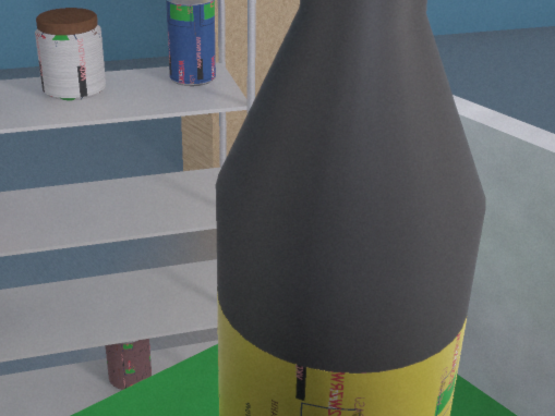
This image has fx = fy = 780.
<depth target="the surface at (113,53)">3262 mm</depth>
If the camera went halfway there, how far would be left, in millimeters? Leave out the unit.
1631
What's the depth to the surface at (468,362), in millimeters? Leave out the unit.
502
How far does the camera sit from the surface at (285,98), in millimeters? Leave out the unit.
195
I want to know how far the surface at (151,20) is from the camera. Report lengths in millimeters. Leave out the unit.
3236
